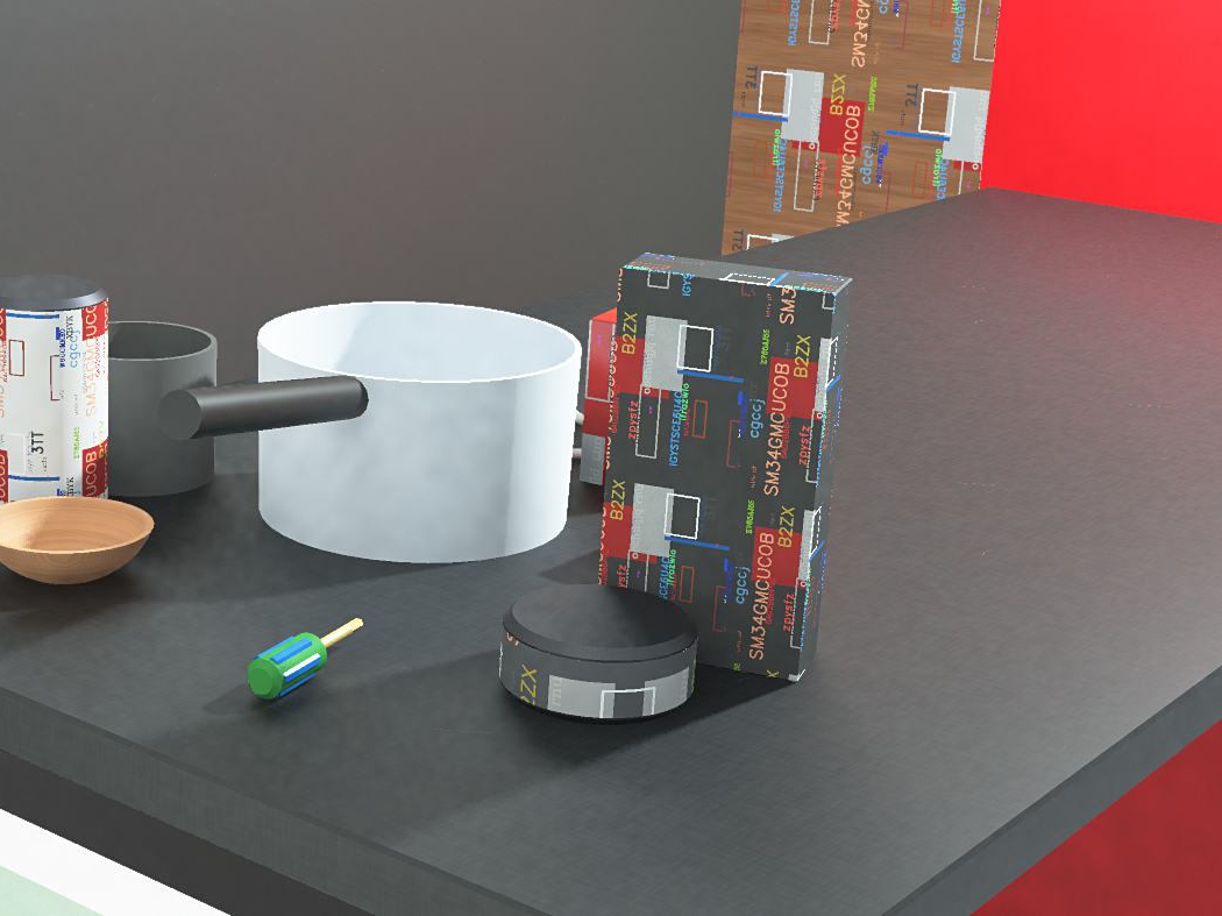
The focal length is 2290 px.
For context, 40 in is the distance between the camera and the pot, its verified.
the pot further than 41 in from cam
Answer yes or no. No
